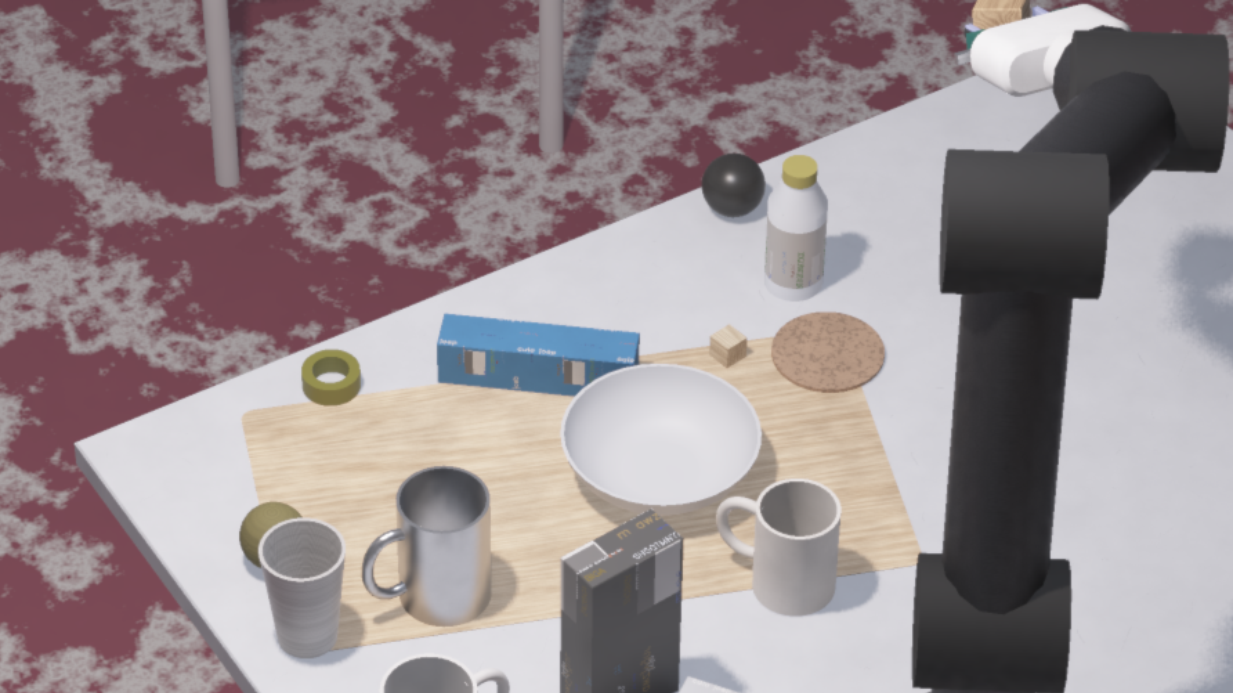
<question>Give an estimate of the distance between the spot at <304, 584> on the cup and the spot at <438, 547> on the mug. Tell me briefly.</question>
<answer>~0.11 m</answer>
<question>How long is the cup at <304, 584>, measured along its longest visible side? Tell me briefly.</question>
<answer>That's around 0.11 m.</answer>
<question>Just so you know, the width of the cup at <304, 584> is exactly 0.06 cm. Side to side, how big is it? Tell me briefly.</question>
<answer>That 0.06 cm doesn't fit this picture. I'd estimate 0.06 m.</answer>
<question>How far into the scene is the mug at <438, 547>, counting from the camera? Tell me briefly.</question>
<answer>3.33 m or so.</answer>
